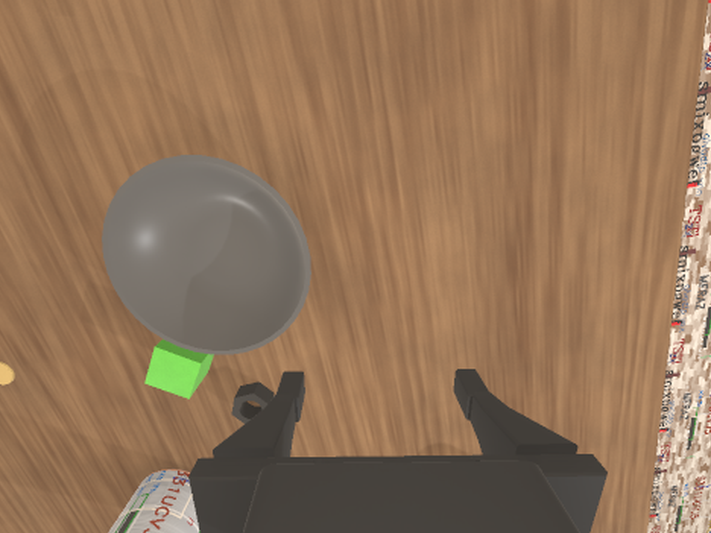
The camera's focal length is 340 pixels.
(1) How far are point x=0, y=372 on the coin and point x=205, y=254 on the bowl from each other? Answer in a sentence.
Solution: The direct distance between point x=0, y=372 on the coin and point x=205, y=254 on the bowl works out to 189 millimeters.
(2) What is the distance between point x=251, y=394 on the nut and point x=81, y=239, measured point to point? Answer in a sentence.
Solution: A string stretched from point x=251, y=394 on the nut to point x=81, y=239 would measure 149 millimeters.
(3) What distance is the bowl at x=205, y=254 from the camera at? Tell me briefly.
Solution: The bowl at x=205, y=254 sits 213 millimeters from the camera.
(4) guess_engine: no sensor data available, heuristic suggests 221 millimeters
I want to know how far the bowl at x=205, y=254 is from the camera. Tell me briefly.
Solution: The bowl at x=205, y=254 is at a depth of 213 millimeters.
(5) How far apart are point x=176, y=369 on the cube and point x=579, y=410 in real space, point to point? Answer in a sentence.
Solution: The straight-line distance between point x=176, y=369 on the cube and point x=579, y=410 is 284 millimeters.
